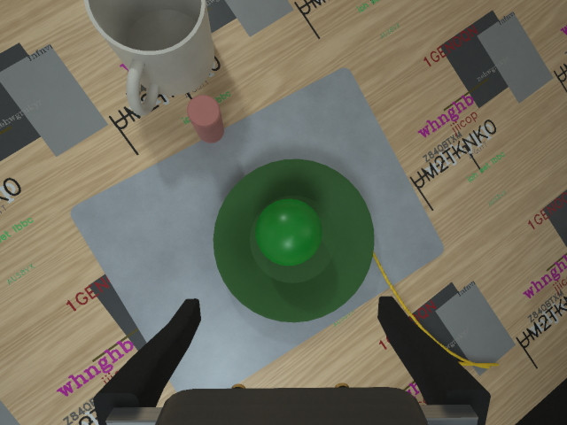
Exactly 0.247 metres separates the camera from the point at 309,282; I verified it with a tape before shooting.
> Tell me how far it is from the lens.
0.247 metres.
